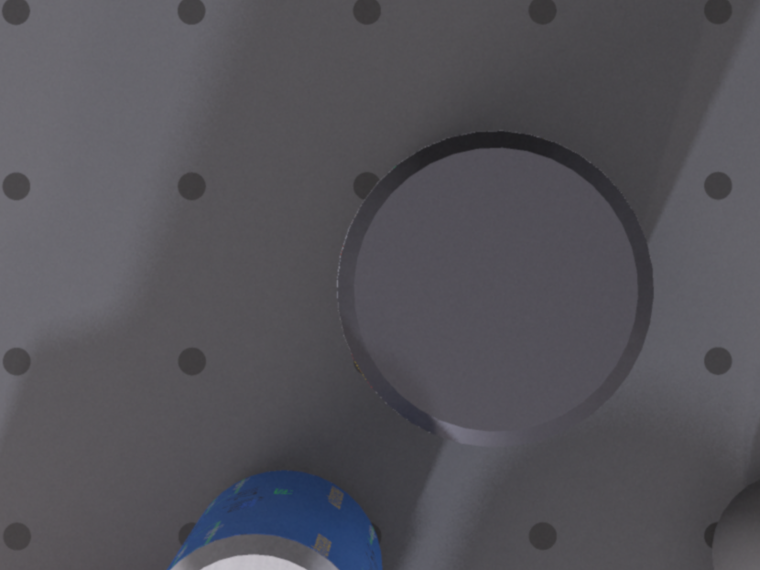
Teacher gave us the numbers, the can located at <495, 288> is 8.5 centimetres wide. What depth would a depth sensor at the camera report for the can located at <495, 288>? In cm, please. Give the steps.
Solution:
Real size ≈ 8.5 cm (your figure)
Edge pixels: (337, 289), (653, 289)
Size in pixels = 653 - 337 = 316 px
Focal length ≈ 2700 px
Distance = focal length · real size / size in pixels = 2700 · 8.5 / 316 = 72.6 cm
